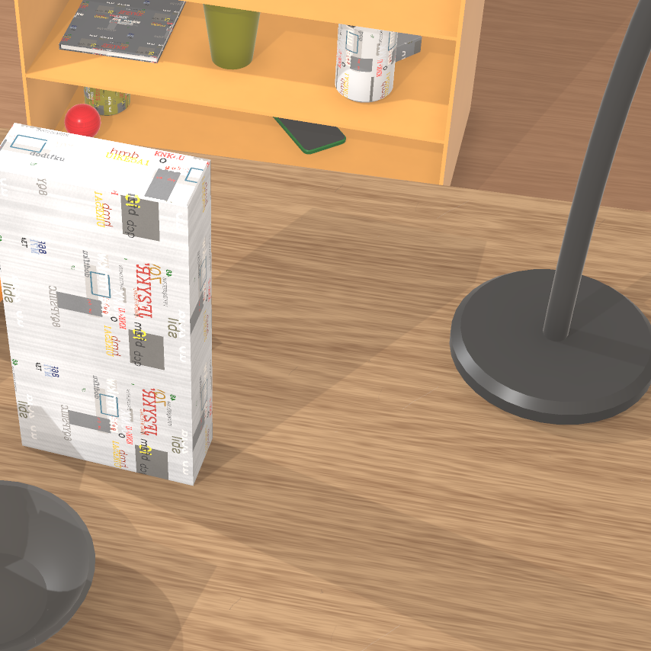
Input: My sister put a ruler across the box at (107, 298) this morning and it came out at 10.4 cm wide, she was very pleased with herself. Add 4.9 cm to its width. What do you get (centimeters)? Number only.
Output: 15.3
